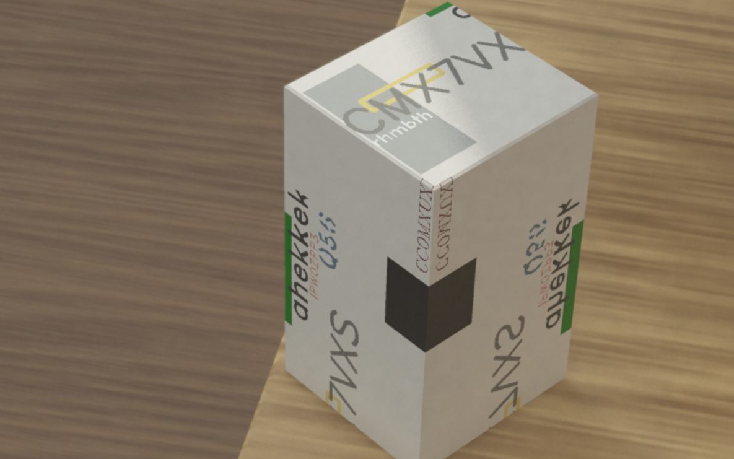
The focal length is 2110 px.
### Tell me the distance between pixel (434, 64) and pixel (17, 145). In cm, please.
around 140.8 cm

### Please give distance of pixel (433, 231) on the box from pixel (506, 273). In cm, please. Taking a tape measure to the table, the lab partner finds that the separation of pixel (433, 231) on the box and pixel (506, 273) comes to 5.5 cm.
5.5 cm

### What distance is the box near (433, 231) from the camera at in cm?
around 67.7 cm

